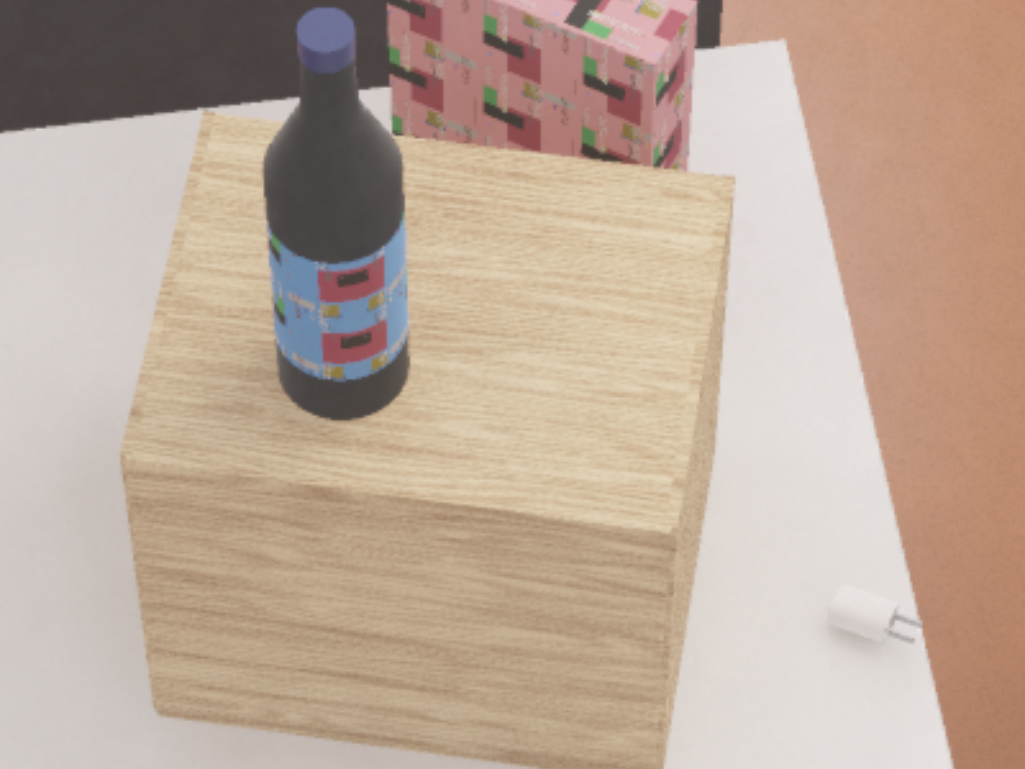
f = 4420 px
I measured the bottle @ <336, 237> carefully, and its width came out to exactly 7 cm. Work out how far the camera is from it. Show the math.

Real size = 7.0 cm (given)
Opposite edges: (268, 218), (404, 208)
Size in pixels = sqrt((404 - 268)^2 + (218 - 208)^2) = 136 px
Depth = focal length * real size / size in pixels = 4420 * 7.0 / 136 = 227.5 cm
